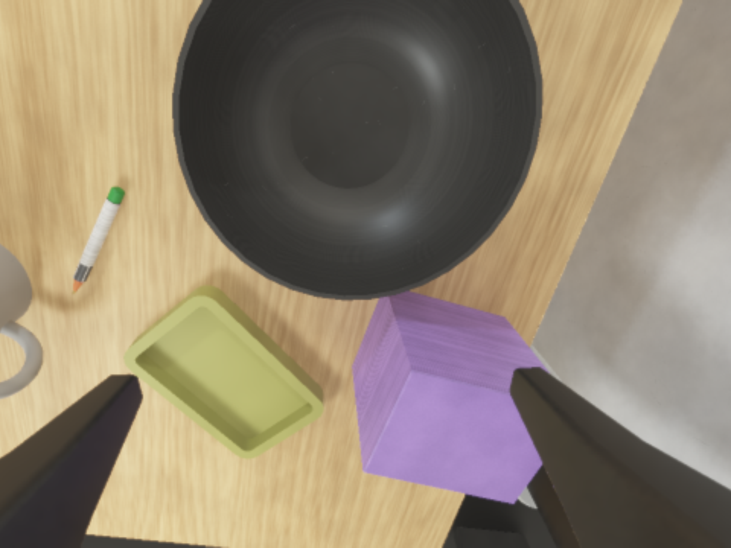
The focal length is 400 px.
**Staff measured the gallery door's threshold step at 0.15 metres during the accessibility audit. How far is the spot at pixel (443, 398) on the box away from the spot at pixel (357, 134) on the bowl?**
0.153 metres

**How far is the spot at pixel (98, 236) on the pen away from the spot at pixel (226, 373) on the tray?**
0.132 metres

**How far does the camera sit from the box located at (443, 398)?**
0.206 metres

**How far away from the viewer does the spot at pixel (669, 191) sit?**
0.464 metres

